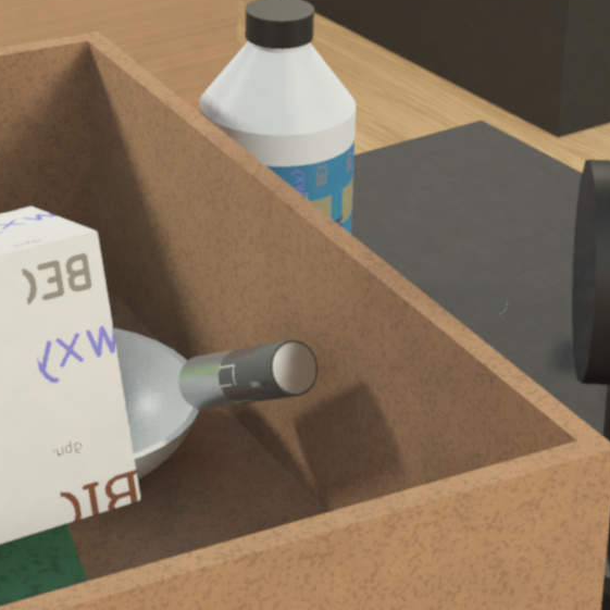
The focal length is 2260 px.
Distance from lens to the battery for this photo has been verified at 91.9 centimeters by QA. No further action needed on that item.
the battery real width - 2.2 centimeters.
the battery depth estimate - 91.9 centimeters.
